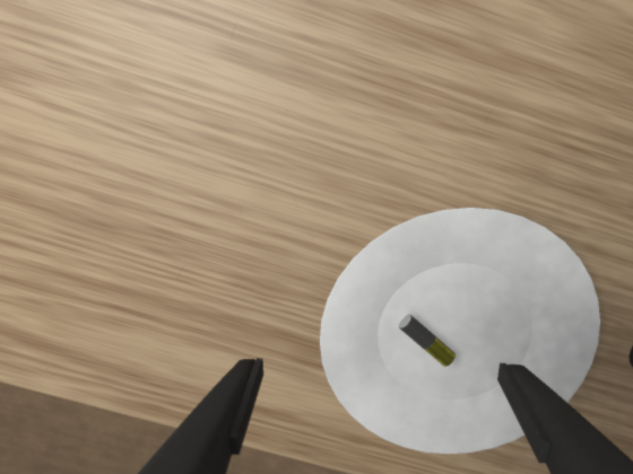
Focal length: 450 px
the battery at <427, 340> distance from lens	13.6 inches
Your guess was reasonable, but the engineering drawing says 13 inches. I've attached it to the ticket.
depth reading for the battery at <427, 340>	13 inches
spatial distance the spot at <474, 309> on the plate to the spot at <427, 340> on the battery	1.7 inches
